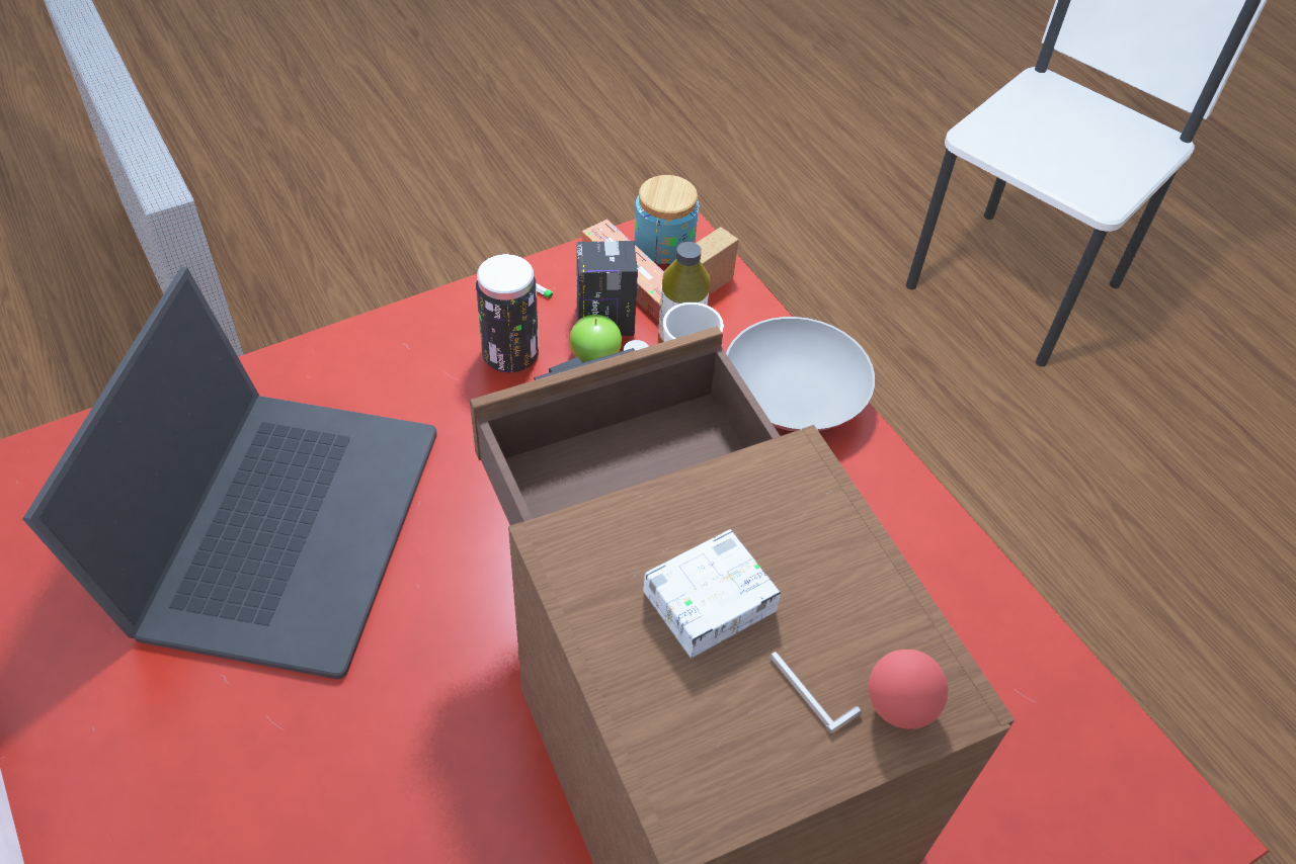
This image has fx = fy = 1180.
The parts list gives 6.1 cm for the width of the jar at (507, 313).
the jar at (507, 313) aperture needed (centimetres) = 6.1
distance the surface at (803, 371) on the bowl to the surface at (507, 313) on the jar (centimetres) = 34.3
